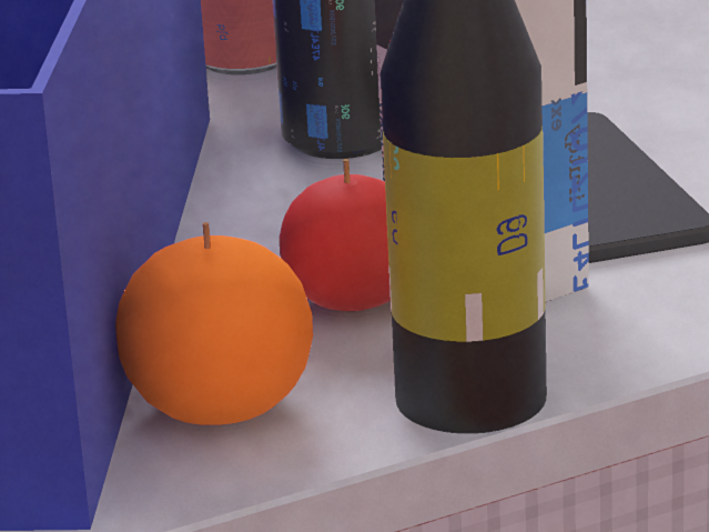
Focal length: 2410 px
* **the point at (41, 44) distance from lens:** 1.22 m
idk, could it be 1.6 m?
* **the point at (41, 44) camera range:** 1.22 m
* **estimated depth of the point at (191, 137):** 1.17 m
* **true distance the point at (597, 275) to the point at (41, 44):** 0.34 m
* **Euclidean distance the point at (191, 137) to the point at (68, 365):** 0.33 m
